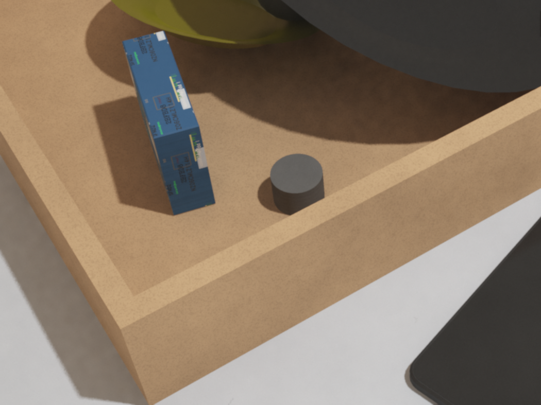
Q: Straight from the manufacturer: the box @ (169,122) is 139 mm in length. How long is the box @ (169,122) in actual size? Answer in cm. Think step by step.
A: Real size ≈ 13.9 cm (from the question)
So the length is 13.9 cm.
